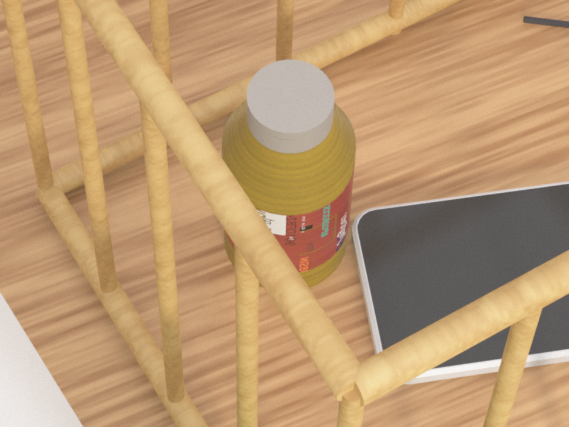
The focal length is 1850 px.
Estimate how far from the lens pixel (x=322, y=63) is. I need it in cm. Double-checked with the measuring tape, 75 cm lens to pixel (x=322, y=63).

75

